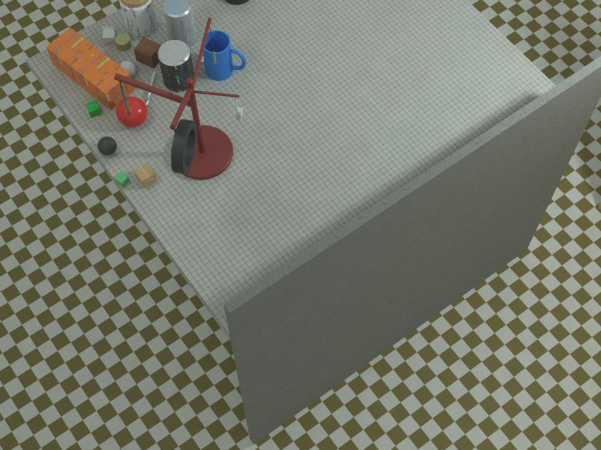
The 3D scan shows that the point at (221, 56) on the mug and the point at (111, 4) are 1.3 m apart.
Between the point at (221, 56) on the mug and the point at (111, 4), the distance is 1.3 m.
